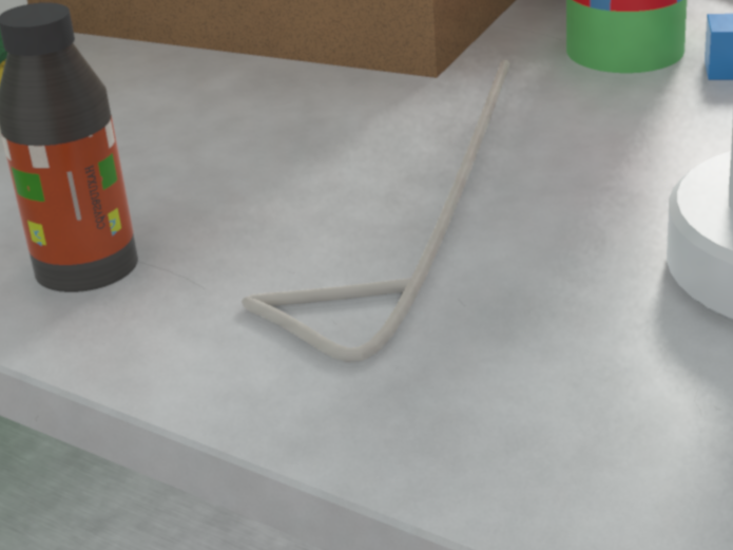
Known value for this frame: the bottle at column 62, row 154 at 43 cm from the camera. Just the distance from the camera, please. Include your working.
Distance from the camera = 43.0 cm (as stated)
Answer: 43.0 cm
